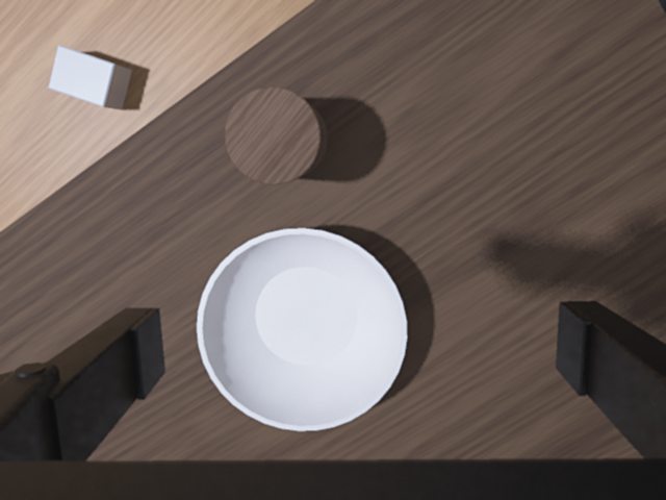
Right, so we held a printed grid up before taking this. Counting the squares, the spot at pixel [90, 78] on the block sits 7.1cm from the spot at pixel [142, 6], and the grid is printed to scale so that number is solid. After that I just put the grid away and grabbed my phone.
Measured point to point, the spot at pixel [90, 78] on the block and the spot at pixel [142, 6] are 7.1cm apart.
